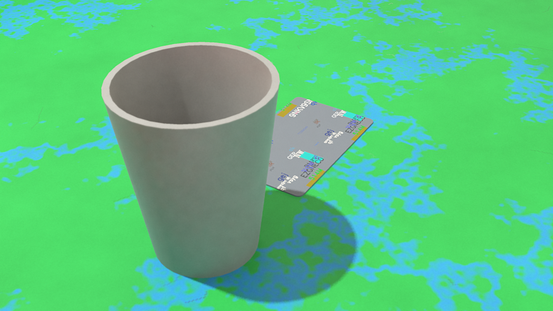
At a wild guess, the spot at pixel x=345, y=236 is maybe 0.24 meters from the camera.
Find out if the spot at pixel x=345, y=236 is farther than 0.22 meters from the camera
Yep.
